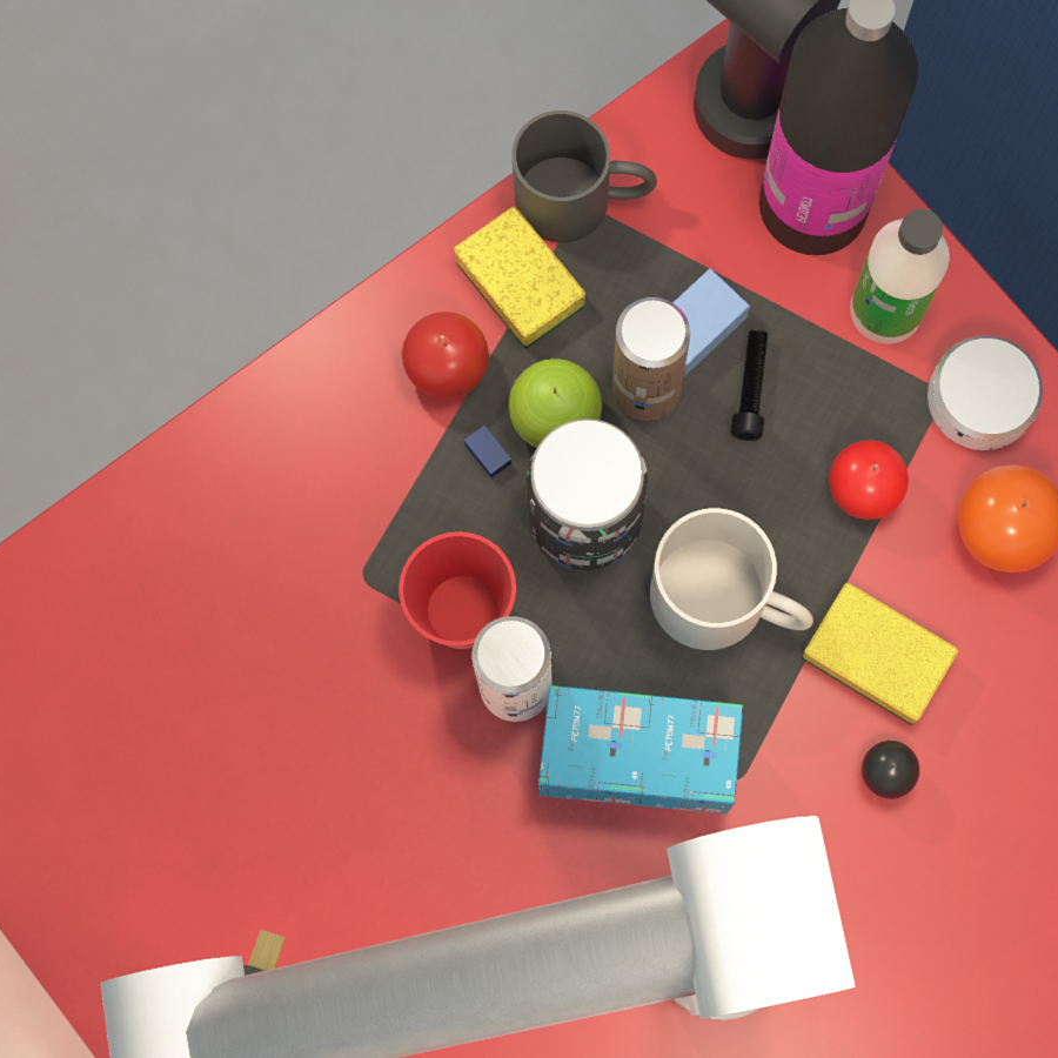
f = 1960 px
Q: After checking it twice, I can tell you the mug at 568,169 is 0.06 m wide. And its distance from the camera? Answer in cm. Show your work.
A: Real size = 6.0 cm, as given
Edge pixels: (520, 212), (607, 142)
Size in the image = √((607 - 520)² + (212 - 142)²) = 112 px
Depth = focal length · real size / size in the image = 1960 · 6.0 / 112 = 105.0 cm
